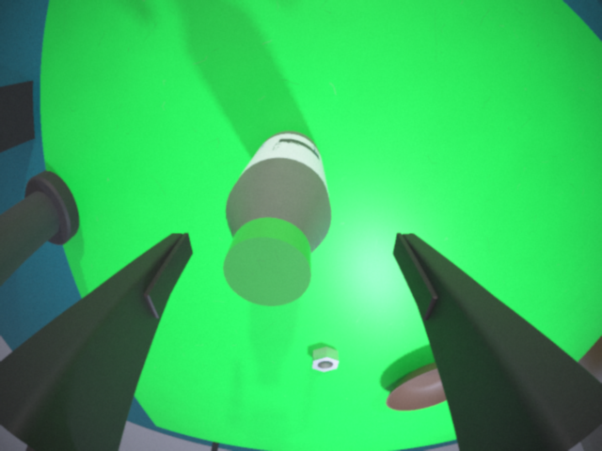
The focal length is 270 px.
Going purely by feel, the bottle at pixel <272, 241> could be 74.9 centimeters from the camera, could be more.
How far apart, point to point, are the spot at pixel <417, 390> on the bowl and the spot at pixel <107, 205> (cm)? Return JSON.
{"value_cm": 53.4}
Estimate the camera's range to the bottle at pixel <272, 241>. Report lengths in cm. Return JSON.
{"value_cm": 8.3}
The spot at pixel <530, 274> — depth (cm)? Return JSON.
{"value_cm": 26.8}
